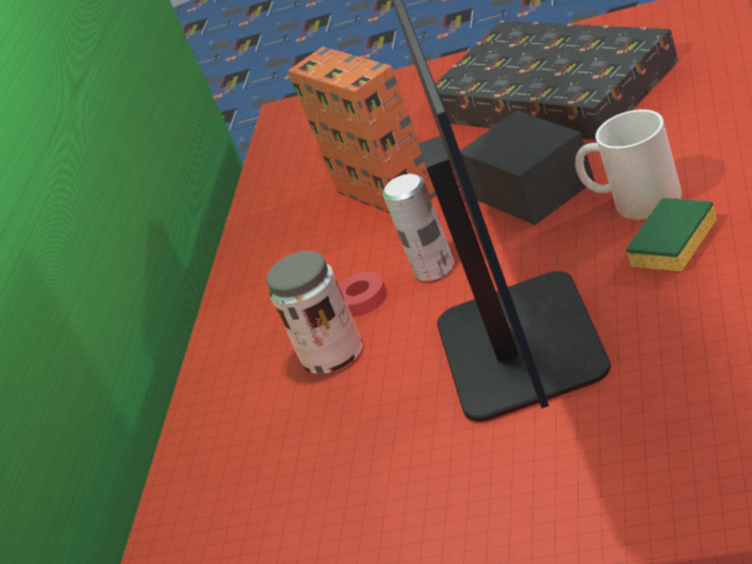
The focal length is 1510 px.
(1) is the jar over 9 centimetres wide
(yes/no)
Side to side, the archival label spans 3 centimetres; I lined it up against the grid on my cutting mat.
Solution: No.
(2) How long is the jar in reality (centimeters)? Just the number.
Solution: 15
